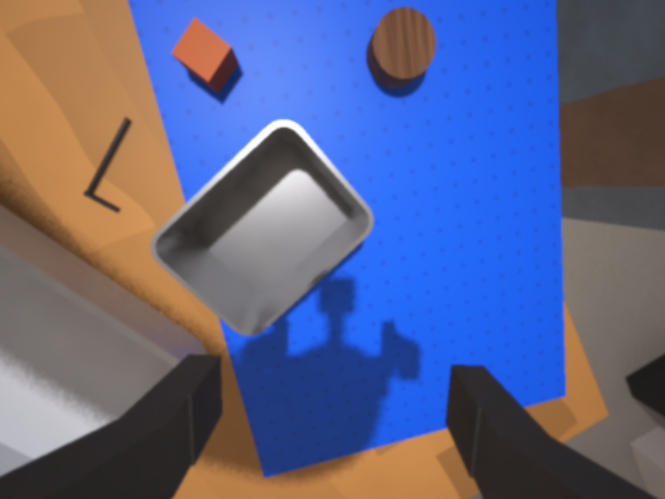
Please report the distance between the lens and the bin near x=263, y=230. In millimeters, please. 234
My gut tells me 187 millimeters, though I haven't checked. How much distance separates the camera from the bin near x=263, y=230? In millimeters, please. 234
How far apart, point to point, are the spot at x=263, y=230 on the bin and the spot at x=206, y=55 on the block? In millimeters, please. 116
